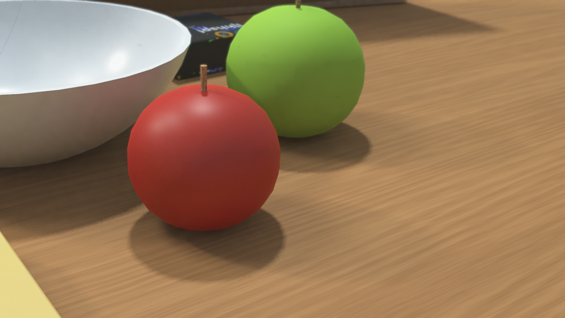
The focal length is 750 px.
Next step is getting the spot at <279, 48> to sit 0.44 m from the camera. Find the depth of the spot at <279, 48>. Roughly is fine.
0.37 m from the camera.
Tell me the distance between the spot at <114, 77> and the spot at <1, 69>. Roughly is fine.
Roughly 0.15 m.
